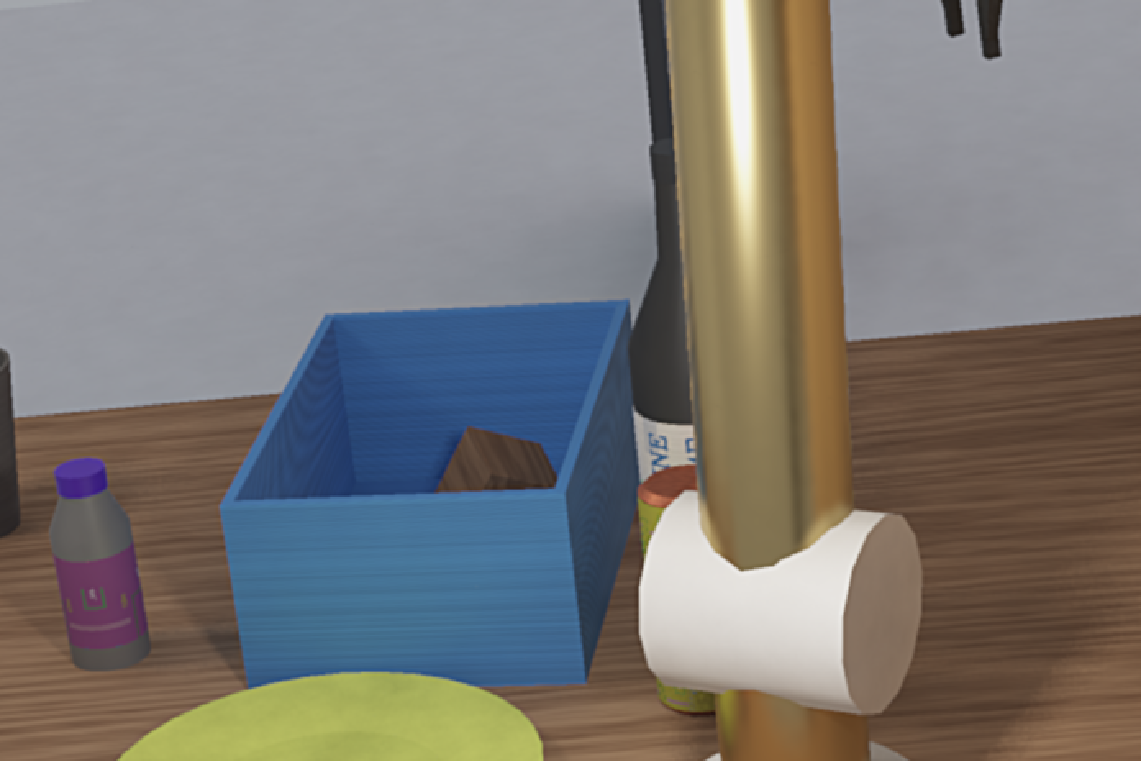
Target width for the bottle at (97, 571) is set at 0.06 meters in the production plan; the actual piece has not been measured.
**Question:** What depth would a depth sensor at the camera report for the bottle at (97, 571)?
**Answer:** 2.01 meters

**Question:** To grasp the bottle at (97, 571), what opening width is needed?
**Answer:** 0.05 meters

